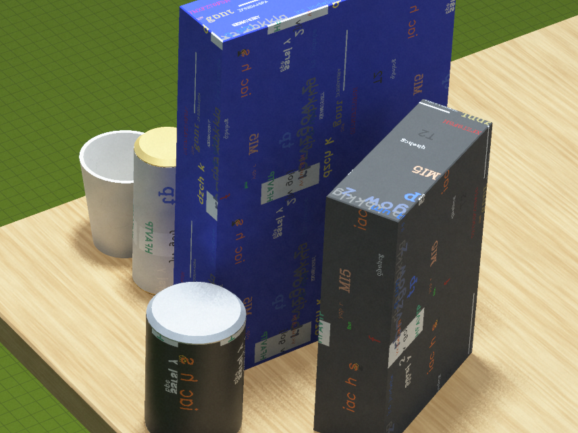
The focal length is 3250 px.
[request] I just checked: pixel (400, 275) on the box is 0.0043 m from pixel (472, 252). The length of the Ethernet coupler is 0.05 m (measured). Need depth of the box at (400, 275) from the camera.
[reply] 2.35 m.
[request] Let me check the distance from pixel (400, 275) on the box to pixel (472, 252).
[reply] I think there's been a mix-up: it looks like 0.14 m, not 0.0043 m.
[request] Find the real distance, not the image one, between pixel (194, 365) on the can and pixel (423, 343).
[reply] 0.18 m.
